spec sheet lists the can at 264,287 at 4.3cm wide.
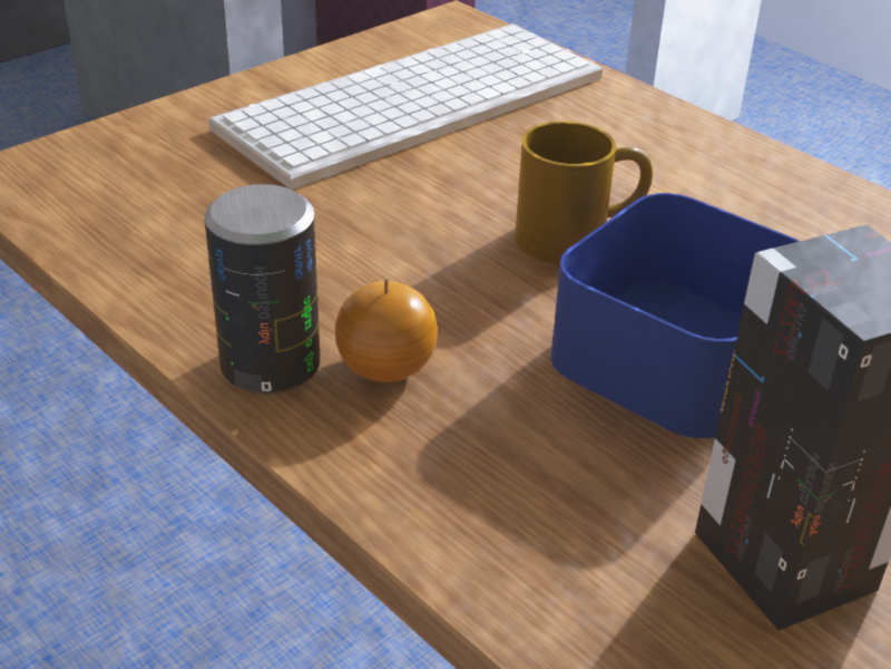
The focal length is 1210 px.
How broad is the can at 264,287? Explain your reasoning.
Actual size ~ 4.3 cm (given)
There's nothing to calculate: the width is 4.3 cm.
